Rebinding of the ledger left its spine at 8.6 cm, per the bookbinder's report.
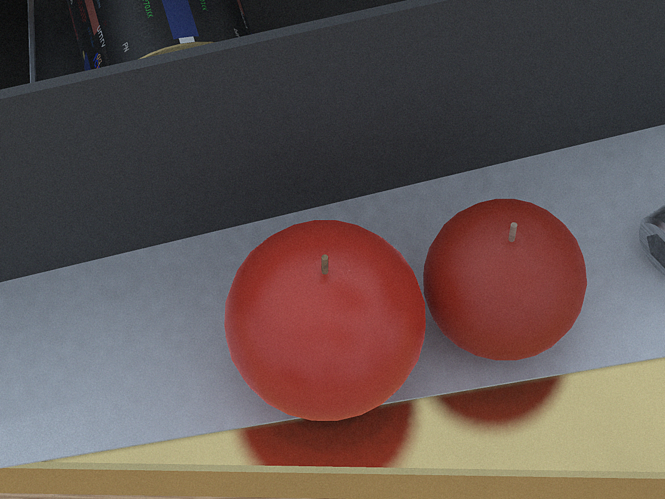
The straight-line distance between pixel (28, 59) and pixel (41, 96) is 15 cm.
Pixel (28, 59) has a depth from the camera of 74.4 cm.
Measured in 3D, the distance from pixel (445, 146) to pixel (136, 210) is 13.5 cm.
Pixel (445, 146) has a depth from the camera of 70.3 cm.
